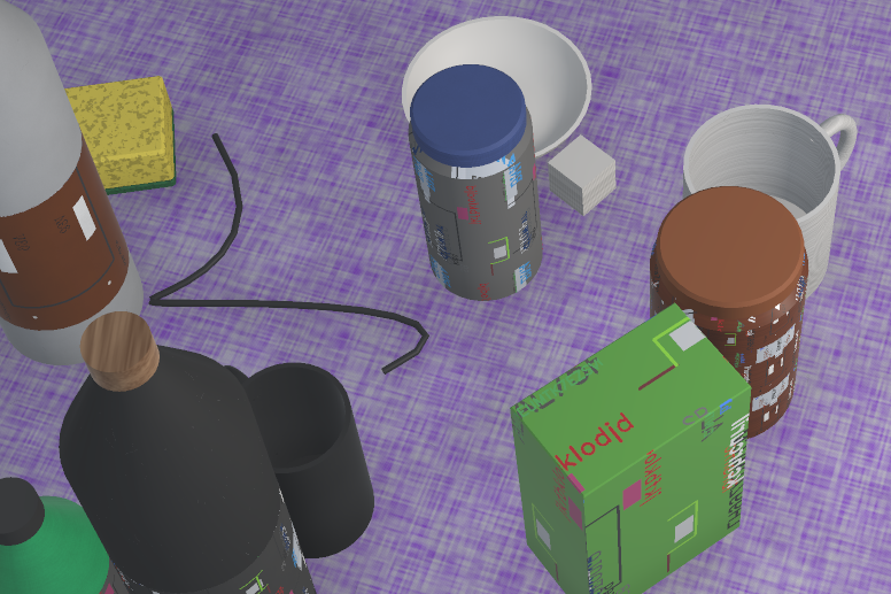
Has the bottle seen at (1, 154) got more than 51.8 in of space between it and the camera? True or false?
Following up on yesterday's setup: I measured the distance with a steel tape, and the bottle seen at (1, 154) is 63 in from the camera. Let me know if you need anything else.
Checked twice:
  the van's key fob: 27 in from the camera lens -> true
